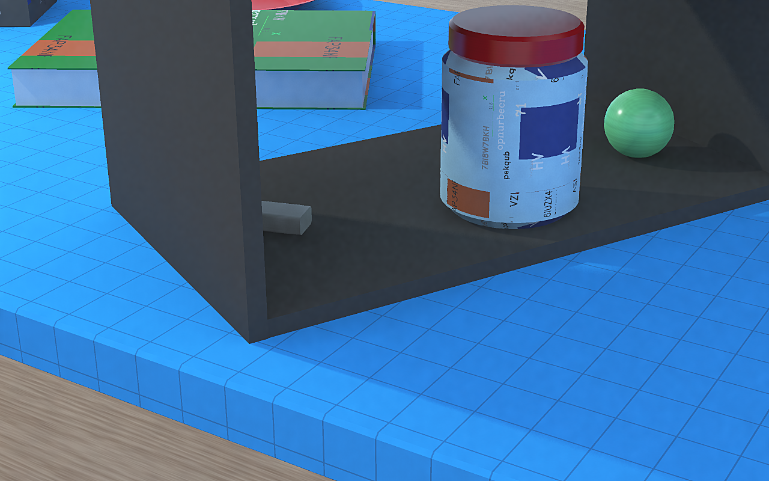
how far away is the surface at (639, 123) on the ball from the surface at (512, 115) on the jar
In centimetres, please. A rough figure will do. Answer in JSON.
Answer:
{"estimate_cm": 13}
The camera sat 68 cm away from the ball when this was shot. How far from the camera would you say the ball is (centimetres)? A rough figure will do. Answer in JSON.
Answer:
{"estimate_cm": 68}
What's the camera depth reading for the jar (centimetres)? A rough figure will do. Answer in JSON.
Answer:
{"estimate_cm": 58}
